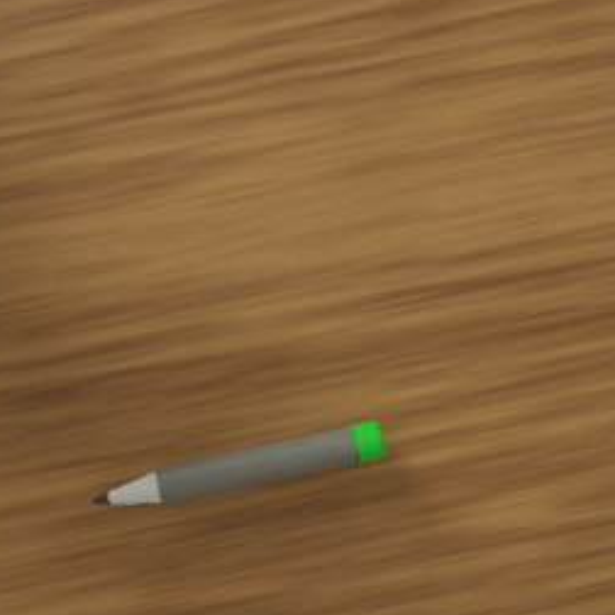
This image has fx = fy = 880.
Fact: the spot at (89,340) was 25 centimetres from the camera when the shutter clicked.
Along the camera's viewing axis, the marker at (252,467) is 24 centimetres out.
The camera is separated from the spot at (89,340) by 25 centimetres.
